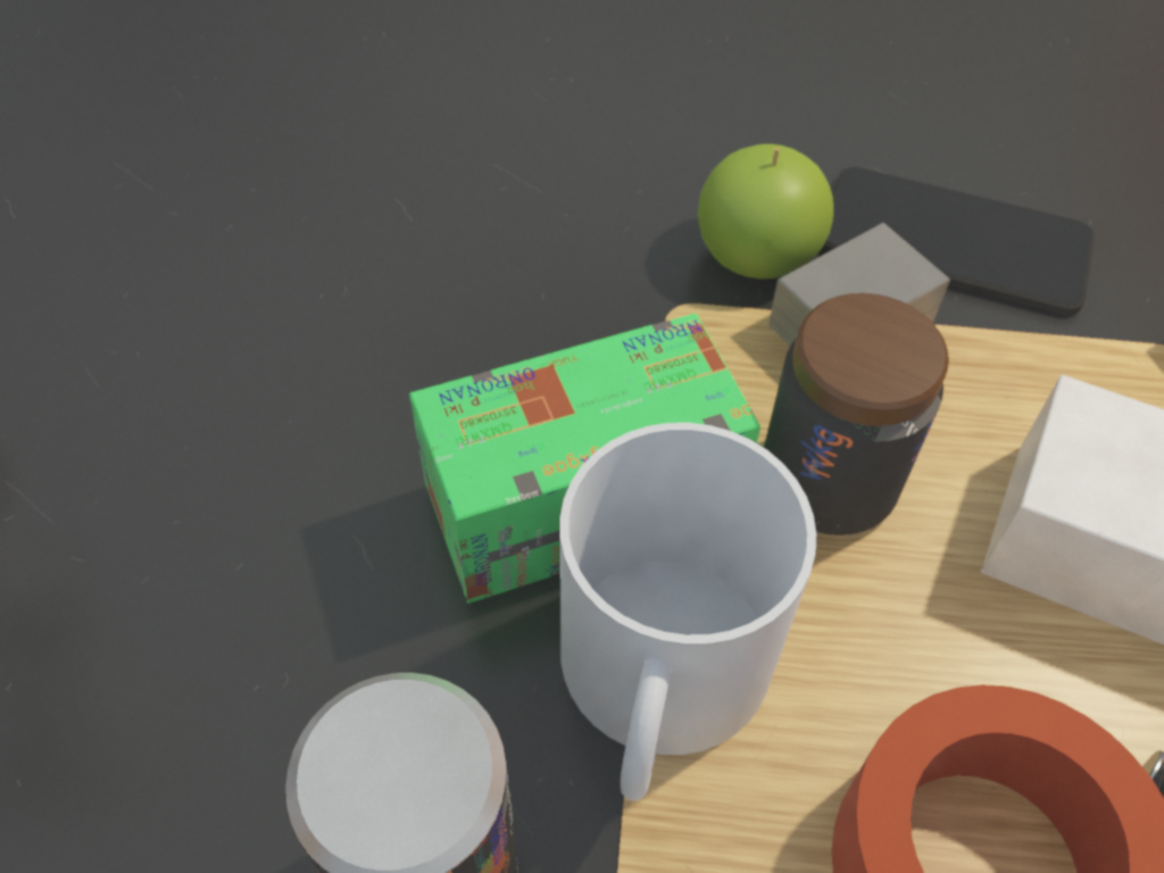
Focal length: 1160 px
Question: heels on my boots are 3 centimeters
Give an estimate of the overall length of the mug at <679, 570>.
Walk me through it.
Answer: Depth ~ 45.3 cm
Endpoints: (688, 423), (688, 753)
Span in pixels = 753 - 423 = 330 px
Actual span = depth * span in pixels / focal length = 45.3 * 330 / 1160 = 12.9 cm
